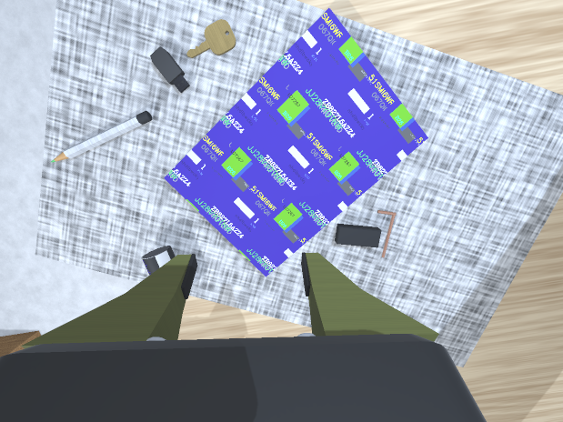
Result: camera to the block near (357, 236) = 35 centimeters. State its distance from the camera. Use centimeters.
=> That's 35 centimeters.
